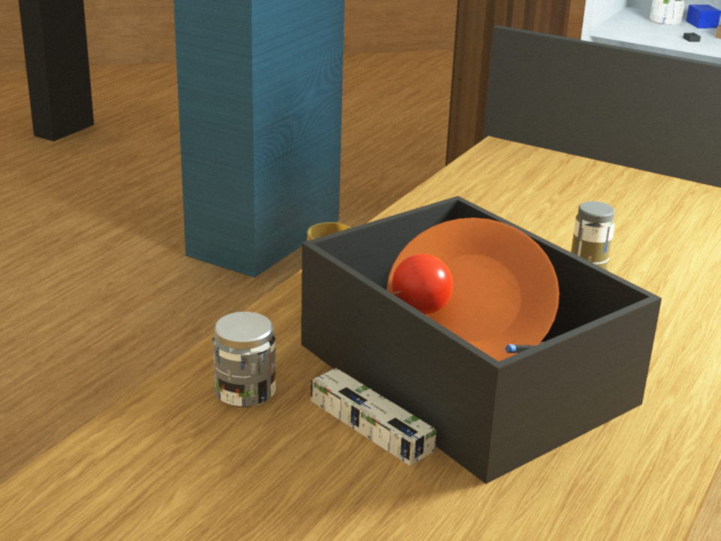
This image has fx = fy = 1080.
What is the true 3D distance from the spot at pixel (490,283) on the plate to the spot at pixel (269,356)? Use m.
0.32
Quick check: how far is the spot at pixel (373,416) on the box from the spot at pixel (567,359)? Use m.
0.26
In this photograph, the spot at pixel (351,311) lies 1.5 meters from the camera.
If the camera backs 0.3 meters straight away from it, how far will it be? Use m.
1.8
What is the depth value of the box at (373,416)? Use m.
1.41
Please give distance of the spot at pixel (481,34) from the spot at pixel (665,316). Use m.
1.48
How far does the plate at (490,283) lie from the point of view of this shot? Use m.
1.52
